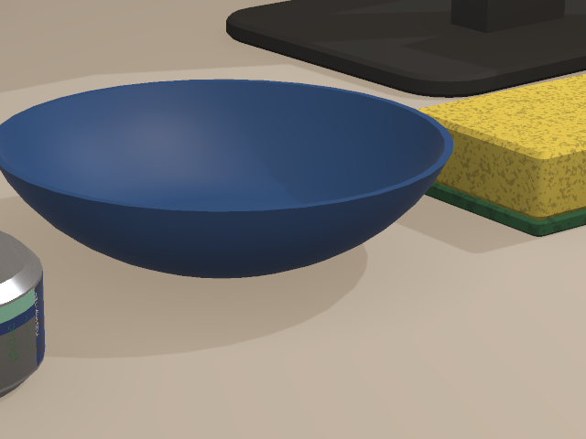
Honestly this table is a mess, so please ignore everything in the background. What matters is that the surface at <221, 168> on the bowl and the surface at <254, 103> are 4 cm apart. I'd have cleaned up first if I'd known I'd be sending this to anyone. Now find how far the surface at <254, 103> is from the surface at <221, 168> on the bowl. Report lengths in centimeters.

It's 4 cm.

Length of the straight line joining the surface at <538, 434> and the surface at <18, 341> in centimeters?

It comes to 20.1 cm.

